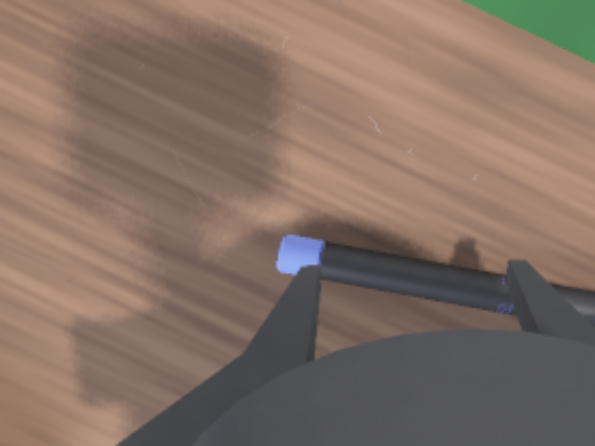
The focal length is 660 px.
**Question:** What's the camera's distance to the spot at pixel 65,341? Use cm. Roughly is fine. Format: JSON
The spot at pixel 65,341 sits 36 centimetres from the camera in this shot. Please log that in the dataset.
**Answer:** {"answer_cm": 36}

